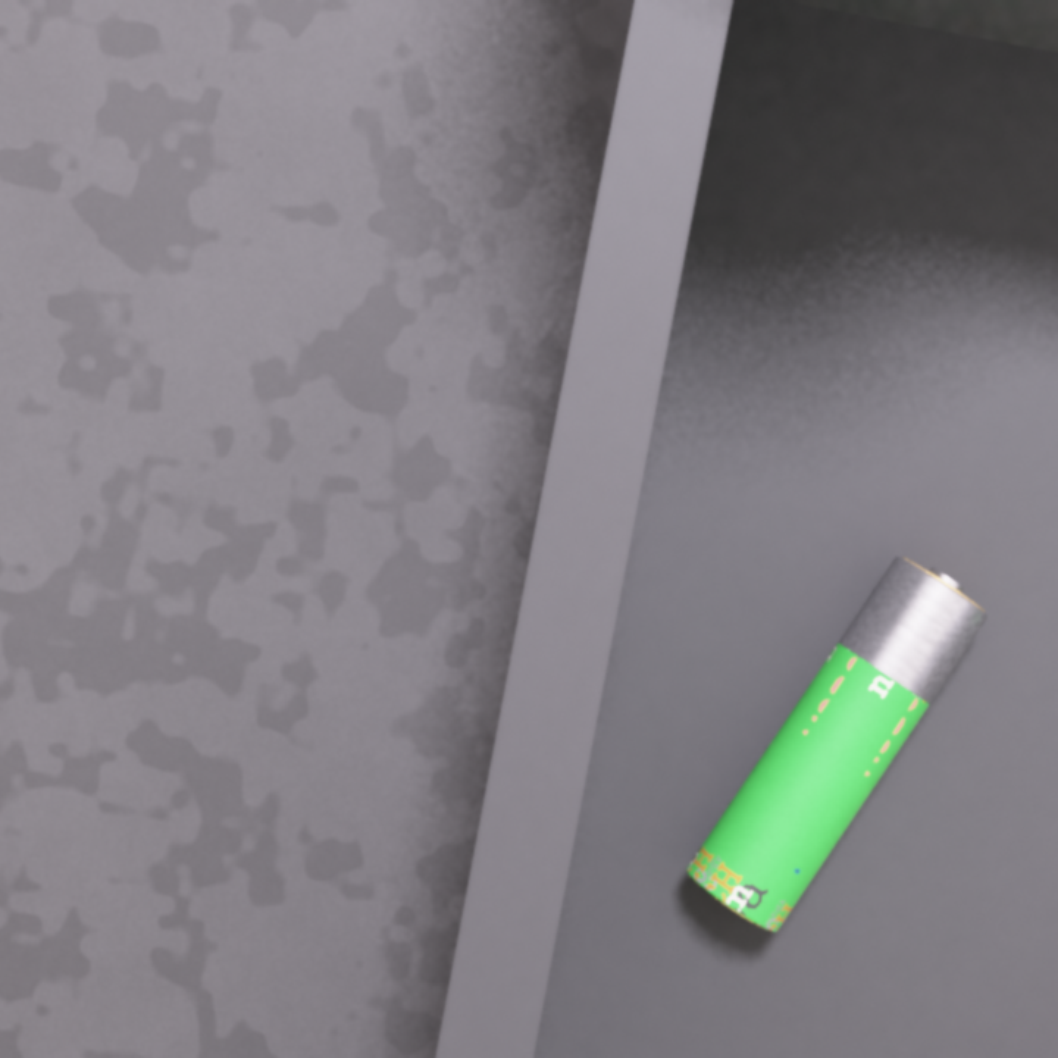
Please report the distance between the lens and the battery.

Depth: 33.5cm.

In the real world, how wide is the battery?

Approximately 1.4cm.

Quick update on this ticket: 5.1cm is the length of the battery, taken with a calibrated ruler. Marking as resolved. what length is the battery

It's 5.1cm long.

